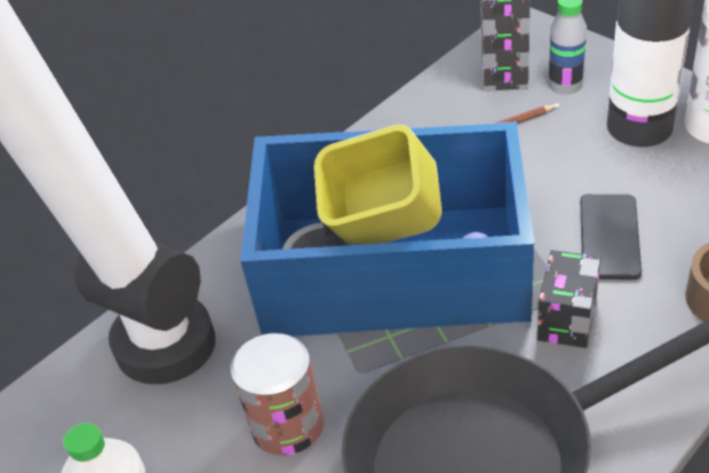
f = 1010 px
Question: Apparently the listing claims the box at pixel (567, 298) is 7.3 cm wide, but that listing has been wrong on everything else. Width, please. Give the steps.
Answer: Distance from the camera ≈ 105.4 cm
Edge pixels: (539, 294), (595, 302)
Size in the image = sqrt((595 - 539)^2 + (302 - 294)^2) = 57 px
True size = distance from the camera * size in the image / focal length = 105.4 * 57 / 1010 = 5.9 cm
